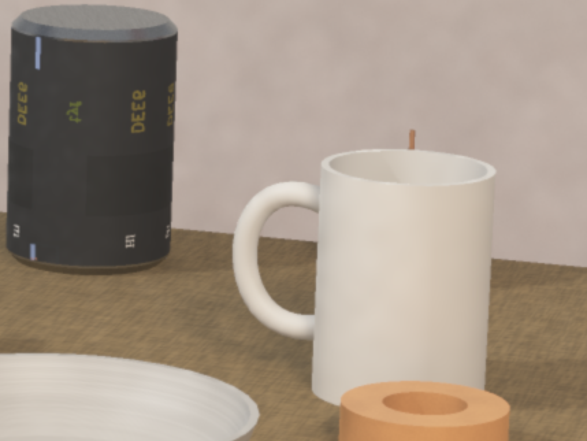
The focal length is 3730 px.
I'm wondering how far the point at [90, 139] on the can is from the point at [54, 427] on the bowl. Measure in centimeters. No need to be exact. 29 centimetres.
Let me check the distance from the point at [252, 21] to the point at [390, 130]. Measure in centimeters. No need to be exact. 10 centimetres.
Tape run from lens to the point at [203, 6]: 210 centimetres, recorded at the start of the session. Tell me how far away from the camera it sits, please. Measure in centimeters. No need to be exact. 210 centimetres.
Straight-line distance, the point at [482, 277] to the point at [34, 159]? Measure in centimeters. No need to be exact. 27 centimetres.
